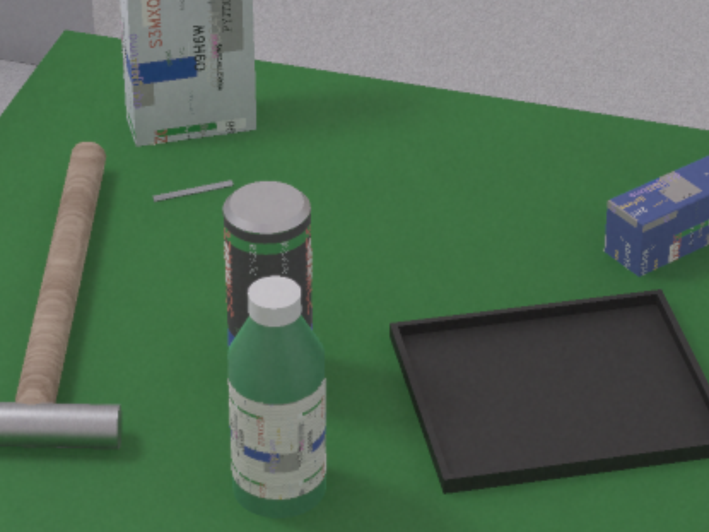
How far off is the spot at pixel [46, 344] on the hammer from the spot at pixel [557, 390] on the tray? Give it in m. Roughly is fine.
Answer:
approx. 0.3m
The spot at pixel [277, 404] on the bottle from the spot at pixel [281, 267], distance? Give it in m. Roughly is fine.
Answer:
approx. 0.1m
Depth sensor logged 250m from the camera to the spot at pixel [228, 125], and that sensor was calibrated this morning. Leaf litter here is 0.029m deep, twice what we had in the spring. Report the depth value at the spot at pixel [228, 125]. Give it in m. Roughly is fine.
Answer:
250m can't be right. It looks like about 1.8m.
